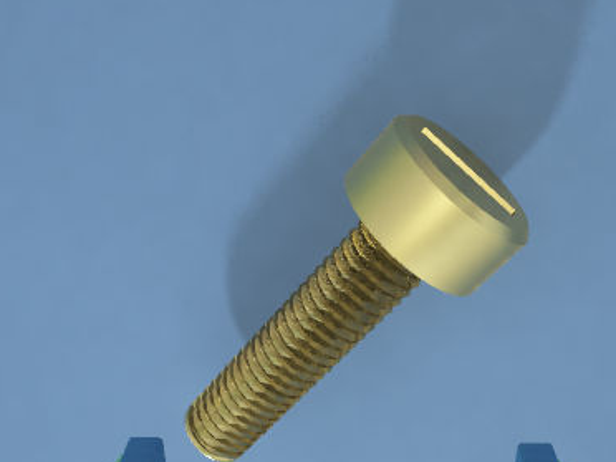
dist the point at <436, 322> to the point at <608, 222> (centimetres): 5
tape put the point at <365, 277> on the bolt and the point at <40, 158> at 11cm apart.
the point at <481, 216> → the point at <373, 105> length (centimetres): 5
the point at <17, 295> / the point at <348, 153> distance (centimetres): 12
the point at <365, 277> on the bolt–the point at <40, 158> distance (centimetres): 11
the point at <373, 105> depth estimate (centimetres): 17
